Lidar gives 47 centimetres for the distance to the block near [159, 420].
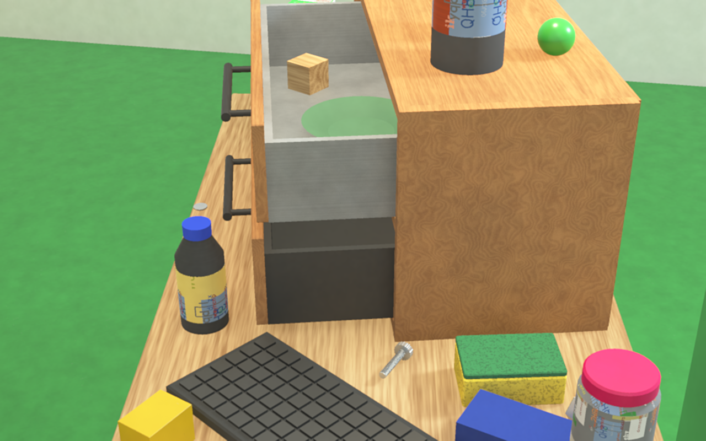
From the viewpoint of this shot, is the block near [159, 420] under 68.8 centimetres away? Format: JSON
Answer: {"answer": true}
